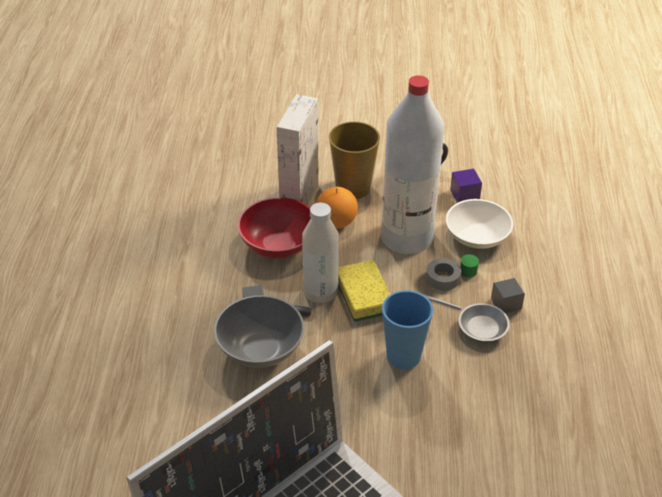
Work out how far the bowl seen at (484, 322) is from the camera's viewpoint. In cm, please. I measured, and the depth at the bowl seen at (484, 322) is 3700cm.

About 157cm, going by the photo. Is 3700cm a typo?

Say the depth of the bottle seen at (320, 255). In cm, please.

153cm

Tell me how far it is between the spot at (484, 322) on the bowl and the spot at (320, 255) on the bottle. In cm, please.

27cm

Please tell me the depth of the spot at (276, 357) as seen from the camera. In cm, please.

151cm

